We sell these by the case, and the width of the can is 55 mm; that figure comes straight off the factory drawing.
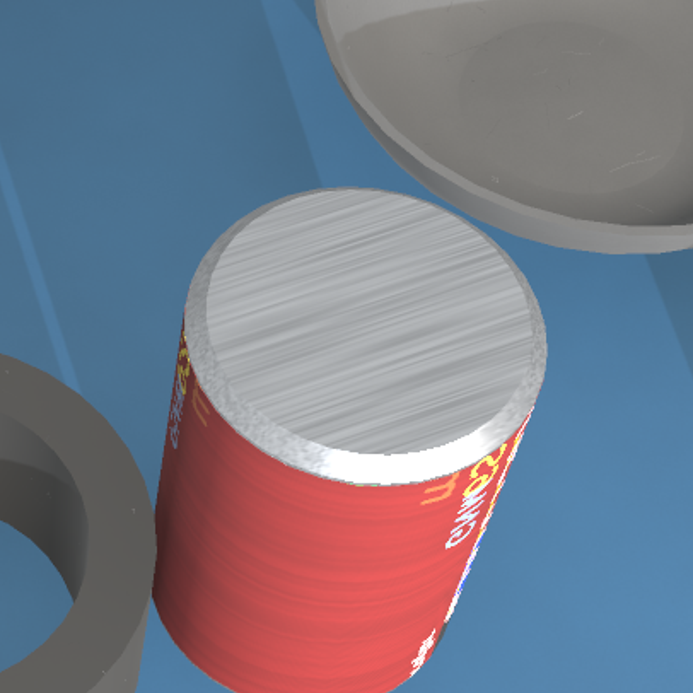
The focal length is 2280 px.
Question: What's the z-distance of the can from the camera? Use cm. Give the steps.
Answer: Real size ~ 5.5 cm (from the question)
Edges: (173, 386), (491, 509)
Size in the image = sqrt((491 - 173)**2 + (509 - 386)**2) = 341 px
Distance = focal length * real size / size in the image = 2280 * 5.5 / 341 = 36.8 cm
